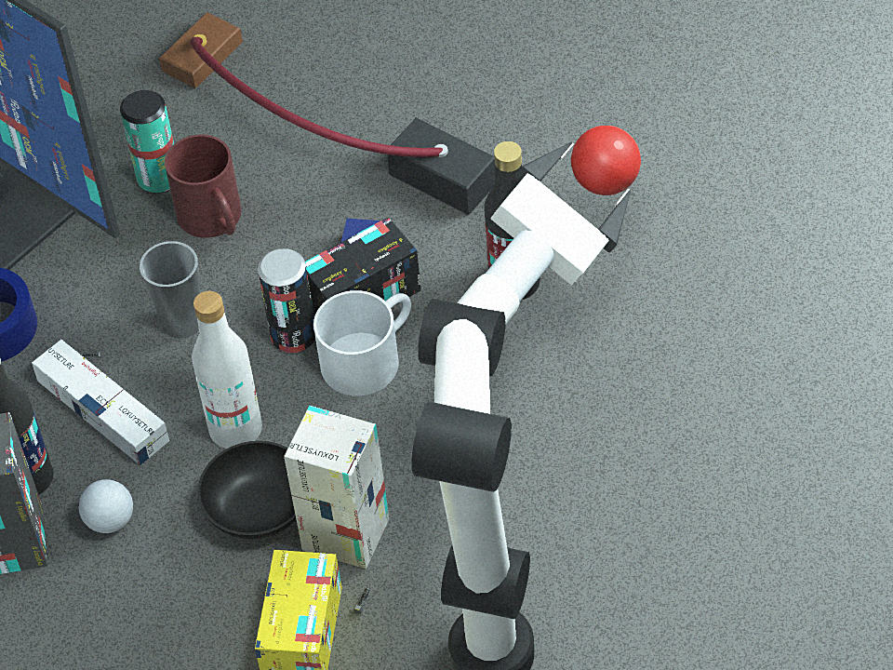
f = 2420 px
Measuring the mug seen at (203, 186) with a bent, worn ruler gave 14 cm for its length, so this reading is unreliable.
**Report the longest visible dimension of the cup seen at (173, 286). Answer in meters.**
0.11 metres.

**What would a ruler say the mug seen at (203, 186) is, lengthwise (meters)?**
0.12 metres.

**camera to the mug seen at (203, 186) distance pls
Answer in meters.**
2.81 metres.

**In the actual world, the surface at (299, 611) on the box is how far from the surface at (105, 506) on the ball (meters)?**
0.26 metres.

